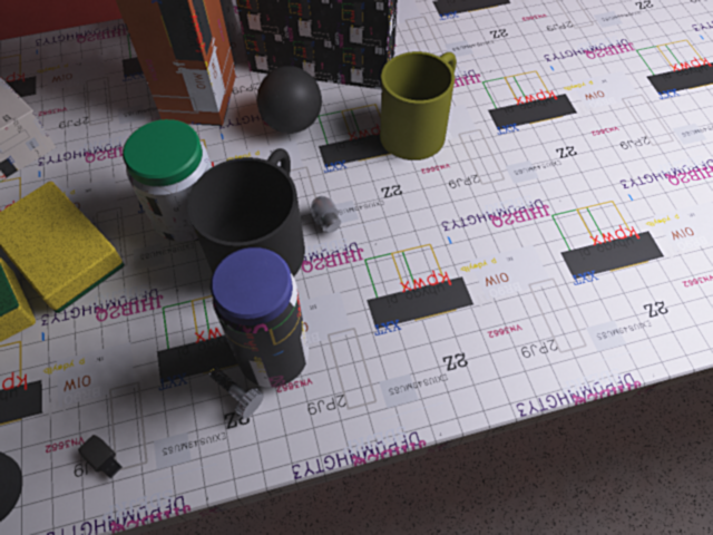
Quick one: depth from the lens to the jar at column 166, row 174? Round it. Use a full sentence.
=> The distance between the lens and the jar at column 166, row 174 is 0.53 m.
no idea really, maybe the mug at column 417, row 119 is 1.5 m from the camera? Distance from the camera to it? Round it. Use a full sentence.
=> In camera coordinates, the mug at column 417, row 119 has a depth of 0.61 m.
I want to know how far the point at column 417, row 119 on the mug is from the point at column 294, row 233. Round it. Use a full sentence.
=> The distance from the point at column 417, row 119 on the mug to the point at column 294, row 233 is 0.17 m.
